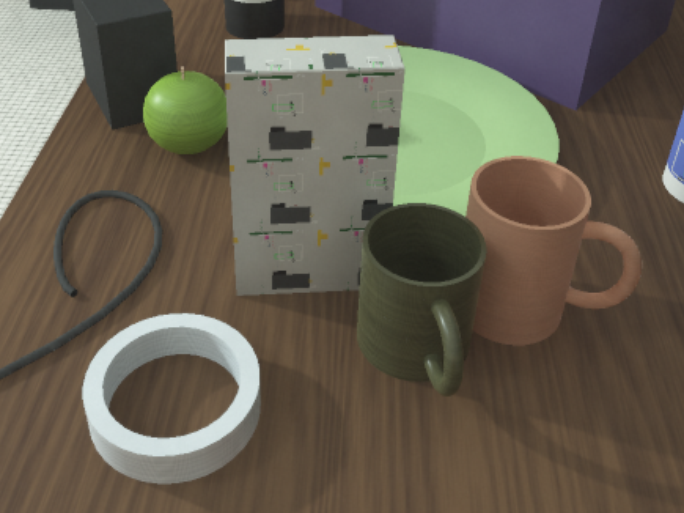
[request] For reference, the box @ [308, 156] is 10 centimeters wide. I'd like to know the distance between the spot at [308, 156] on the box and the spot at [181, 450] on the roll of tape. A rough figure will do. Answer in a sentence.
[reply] The distance from the spot at [308, 156] on the box to the spot at [181, 450] on the roll of tape is 18 centimeters.
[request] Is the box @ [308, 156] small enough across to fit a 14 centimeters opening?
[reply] Yes
